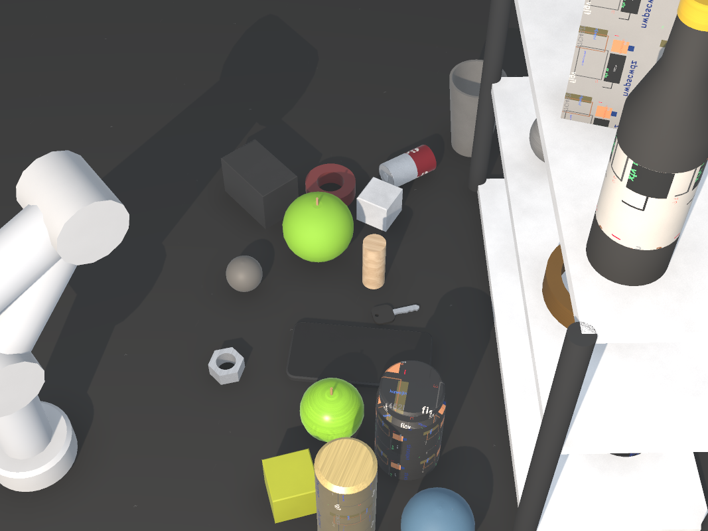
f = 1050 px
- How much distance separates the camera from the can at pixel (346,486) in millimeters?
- The can at pixel (346,486) has a depth from the camera of 861 millimetres.
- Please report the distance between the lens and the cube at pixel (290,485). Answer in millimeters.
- The depth at the cube at pixel (290,485) is 960 millimetres.
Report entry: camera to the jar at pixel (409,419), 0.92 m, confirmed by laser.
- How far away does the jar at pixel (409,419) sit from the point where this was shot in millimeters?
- The camera sees the jar at pixel (409,419) at a depth of 920 millimetres.
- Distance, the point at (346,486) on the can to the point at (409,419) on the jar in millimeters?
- Measured point to point, the point at (346,486) on the can and the point at (409,419) on the jar are 95 millimetres apart.
